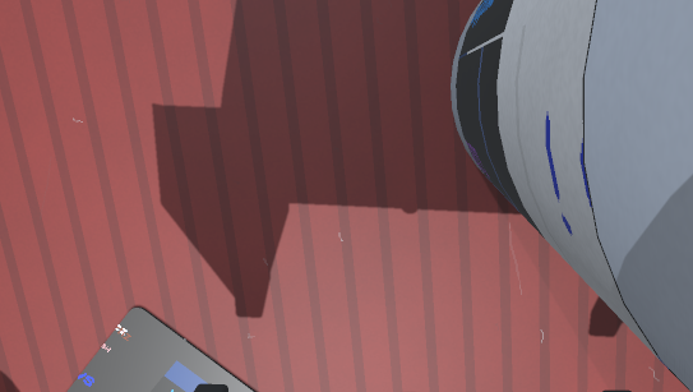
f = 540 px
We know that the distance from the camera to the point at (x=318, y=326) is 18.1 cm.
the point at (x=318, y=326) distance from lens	18.1 cm.
